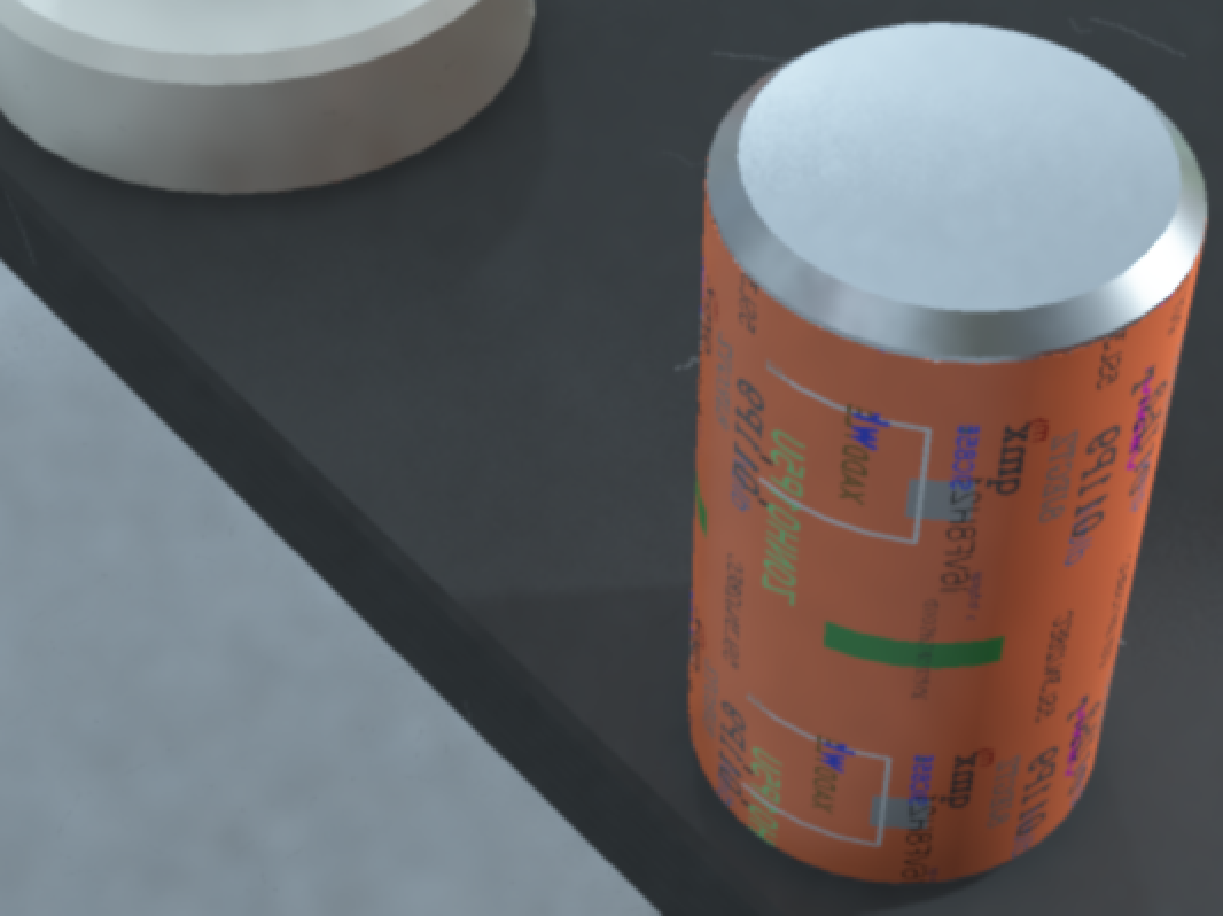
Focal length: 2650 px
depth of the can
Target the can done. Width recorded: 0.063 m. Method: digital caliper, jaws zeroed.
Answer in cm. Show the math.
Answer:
True span = 6.3 cm (as stated)
Endpoints: (698, 446), (1155, 462)
Apparent span = sqrt((1155 - 698)**2 + (462 - 446)**2) = 457 px
Distance = focal length * true span / apparent span = 2650 * 6.3 / 457 = 36.5 cm
